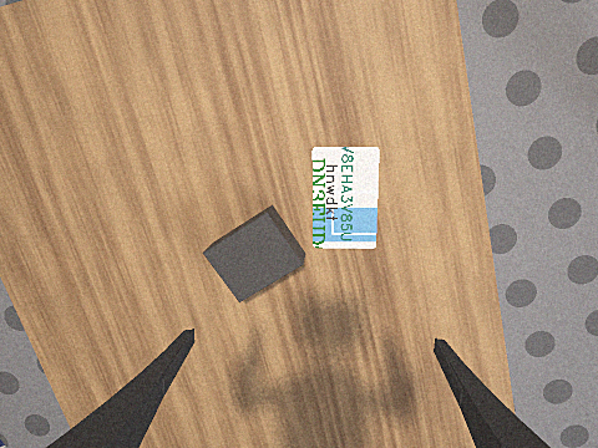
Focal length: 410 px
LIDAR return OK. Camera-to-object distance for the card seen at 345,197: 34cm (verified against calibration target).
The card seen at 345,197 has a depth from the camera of 34cm.
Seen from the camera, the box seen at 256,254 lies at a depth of 33cm.
